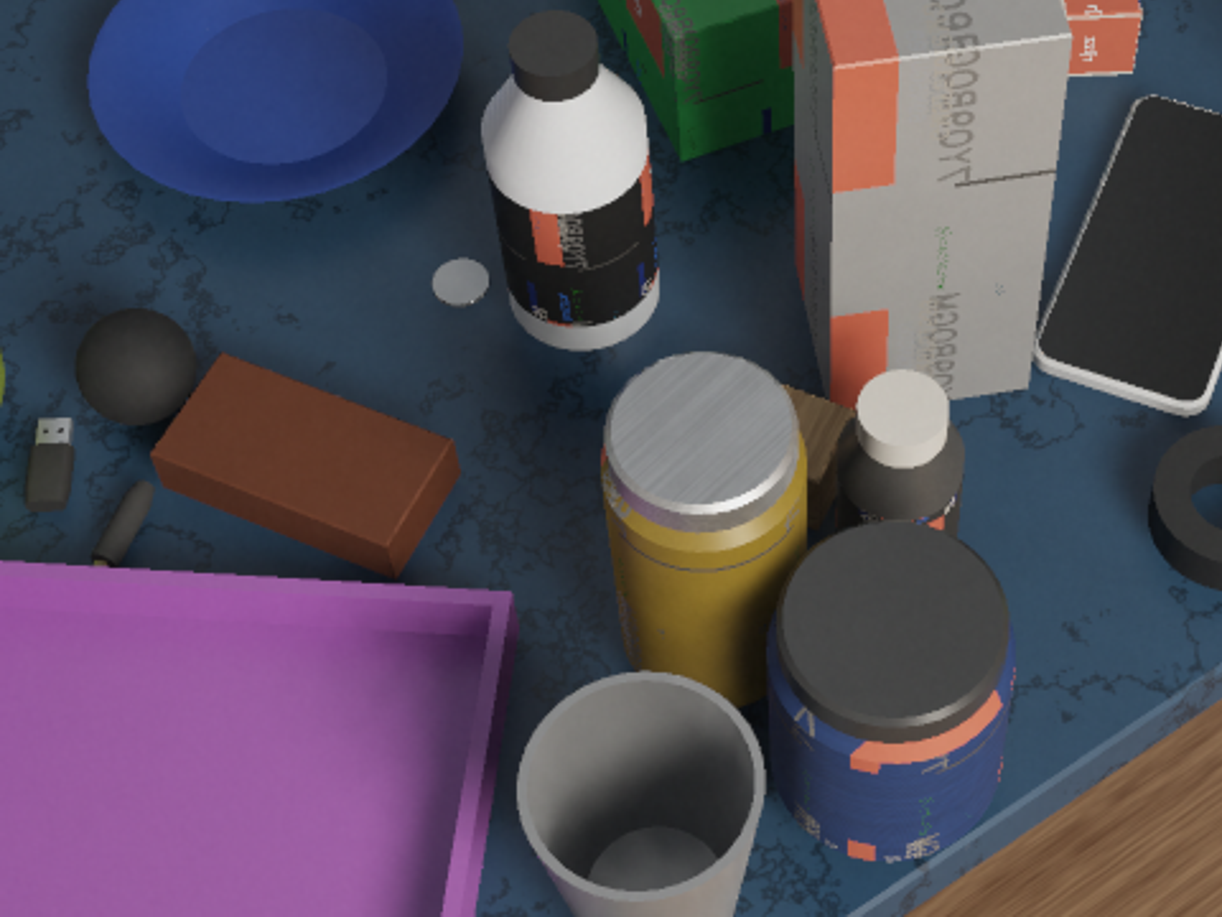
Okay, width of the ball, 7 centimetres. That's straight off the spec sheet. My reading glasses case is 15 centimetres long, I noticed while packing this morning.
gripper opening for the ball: 7 centimetres
